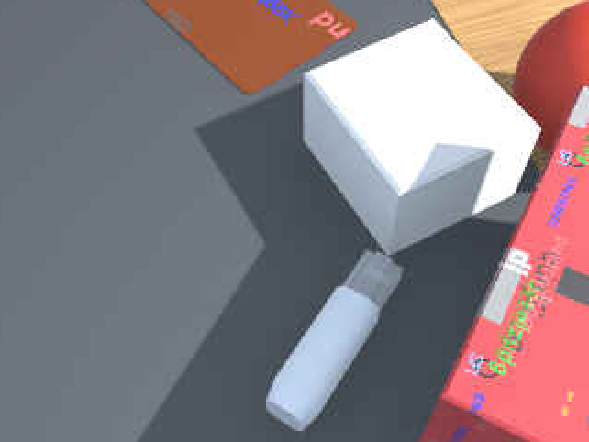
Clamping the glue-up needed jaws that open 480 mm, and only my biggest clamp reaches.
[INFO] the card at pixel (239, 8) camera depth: 284 mm
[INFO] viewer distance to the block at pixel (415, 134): 205 mm
